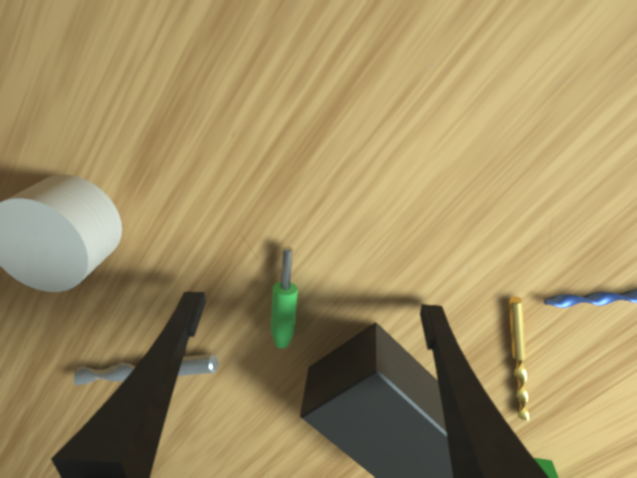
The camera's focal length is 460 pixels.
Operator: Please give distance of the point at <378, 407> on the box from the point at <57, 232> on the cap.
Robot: I get 13 centimeters.
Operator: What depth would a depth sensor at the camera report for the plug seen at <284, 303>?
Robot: Looks like 17.6 centimeters.
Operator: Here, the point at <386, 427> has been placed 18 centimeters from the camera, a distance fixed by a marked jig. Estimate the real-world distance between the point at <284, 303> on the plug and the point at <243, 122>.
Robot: I get 7.1 centimeters.
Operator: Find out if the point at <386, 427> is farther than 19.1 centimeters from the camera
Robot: no
